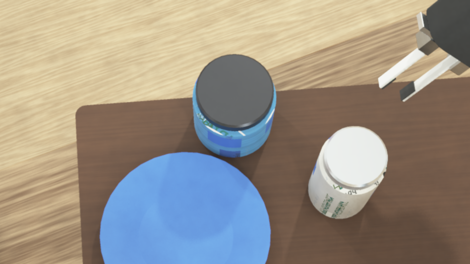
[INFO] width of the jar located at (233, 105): 8.4 cm.
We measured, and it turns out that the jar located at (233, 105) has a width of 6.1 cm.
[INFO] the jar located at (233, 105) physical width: 6.1 cm.
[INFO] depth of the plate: 69.3 cm.
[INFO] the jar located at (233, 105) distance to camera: 64.7 cm.
